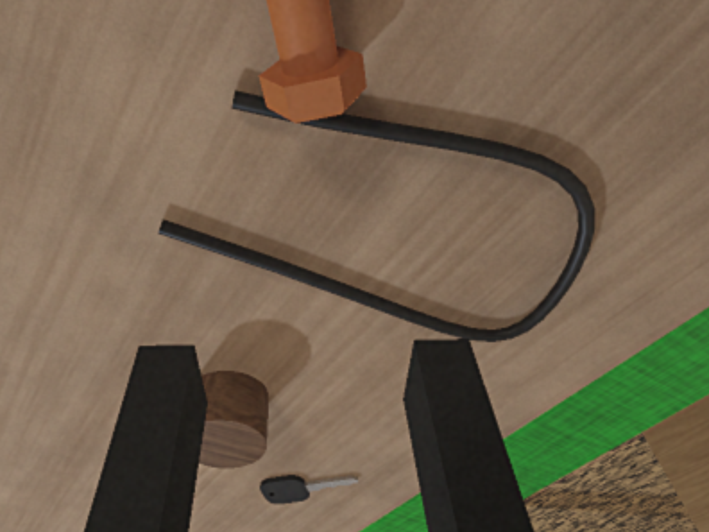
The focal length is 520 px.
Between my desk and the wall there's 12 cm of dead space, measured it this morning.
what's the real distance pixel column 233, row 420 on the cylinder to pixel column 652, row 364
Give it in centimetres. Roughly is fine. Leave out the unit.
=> 20
